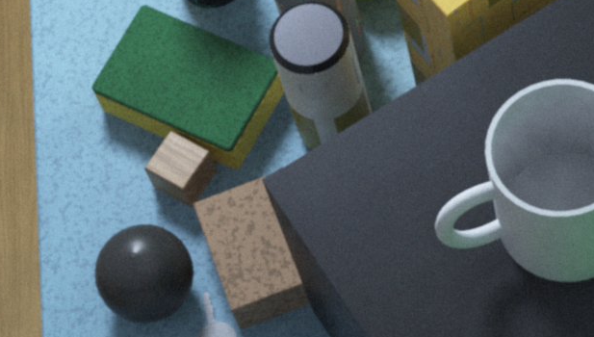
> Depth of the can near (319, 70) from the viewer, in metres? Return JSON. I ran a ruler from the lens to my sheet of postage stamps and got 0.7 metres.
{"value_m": 1.5}
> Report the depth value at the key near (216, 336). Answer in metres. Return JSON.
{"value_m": 1.6}
